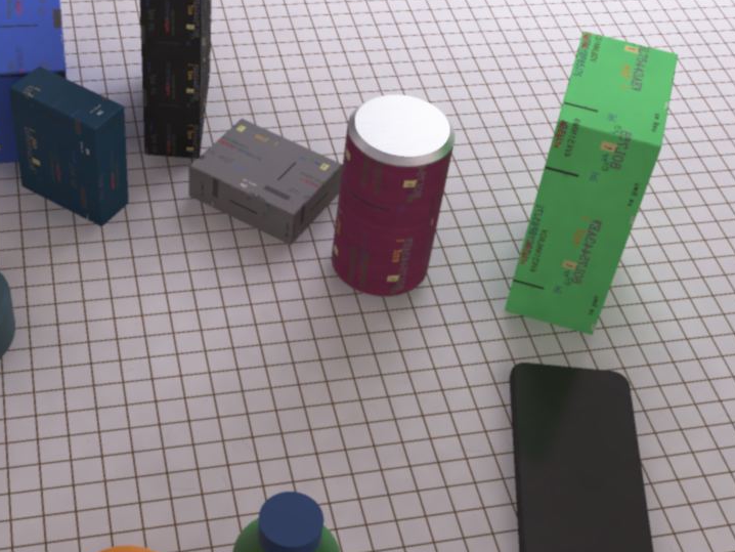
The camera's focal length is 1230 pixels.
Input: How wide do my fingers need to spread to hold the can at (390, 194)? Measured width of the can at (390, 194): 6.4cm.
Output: 6.4cm
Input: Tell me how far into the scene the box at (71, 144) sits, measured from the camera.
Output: ~79.6cm
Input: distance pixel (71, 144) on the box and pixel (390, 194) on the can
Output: ~21.5cm
